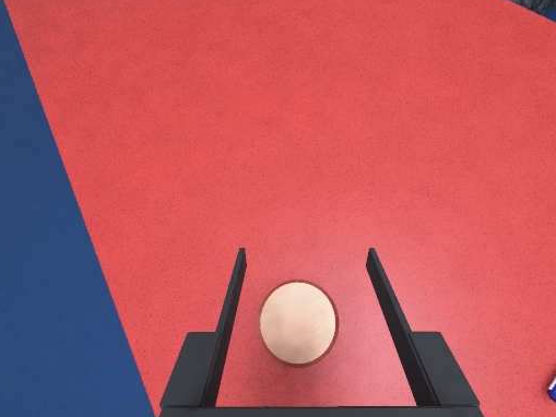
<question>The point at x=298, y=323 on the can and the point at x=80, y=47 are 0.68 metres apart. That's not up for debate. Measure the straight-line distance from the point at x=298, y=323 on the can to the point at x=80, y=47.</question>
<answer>The straight-line distance between the point at x=298, y=323 on the can and the point at x=80, y=47 is 0.68 metres.</answer>
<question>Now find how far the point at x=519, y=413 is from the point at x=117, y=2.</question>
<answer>A string stretched from the point at x=117, y=2 to the point at x=519, y=413 would measure 0.958 metres.</answer>
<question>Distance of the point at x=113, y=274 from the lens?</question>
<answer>The point at x=113, y=274 sits 0.326 metres from the camera.</answer>
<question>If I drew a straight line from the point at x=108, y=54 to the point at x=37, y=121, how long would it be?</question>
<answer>The 3D distance between the point at x=108, y=54 and the point at x=37, y=121 comes to 1.252 metres.</answer>
